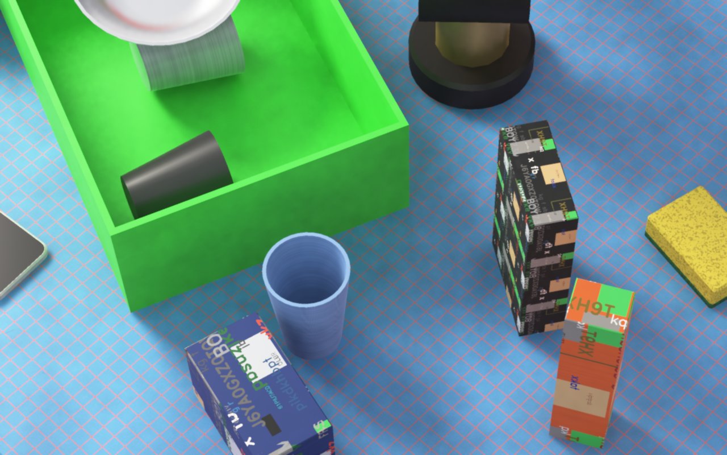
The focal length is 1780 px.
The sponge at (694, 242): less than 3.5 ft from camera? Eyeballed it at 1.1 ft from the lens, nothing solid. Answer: Nope.
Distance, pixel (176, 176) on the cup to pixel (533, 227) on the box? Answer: Estimated: 1.1 ft.
